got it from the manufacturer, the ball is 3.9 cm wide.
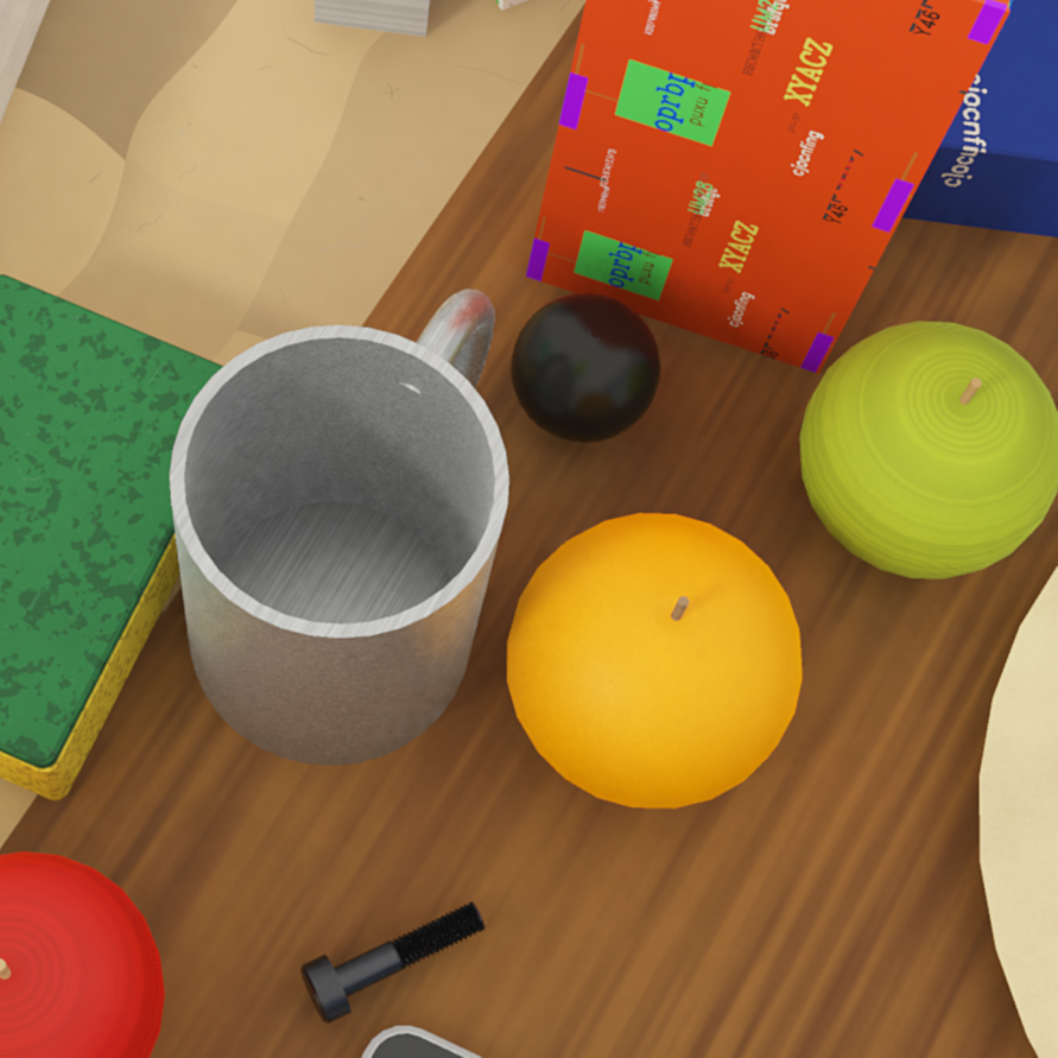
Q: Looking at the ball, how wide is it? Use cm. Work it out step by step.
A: True size = 3.9 cm (as stated)
Answer: 3.9 cm
